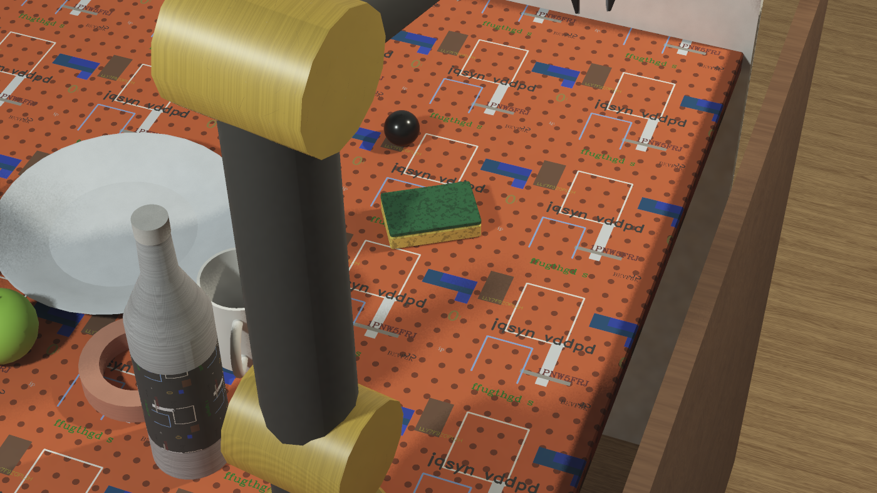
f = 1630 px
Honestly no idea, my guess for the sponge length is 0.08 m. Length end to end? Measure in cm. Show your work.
Depth ≈ 169.3 cm
Endpoints: (384, 221), (477, 207)
Span in pixels = sqrt((477 - 384)^2 + (221 - 207)^2) = 94 px
Actual span = depth * span in pixels / focal length = 169.3 * 94 / 1630 = 9.8 cm
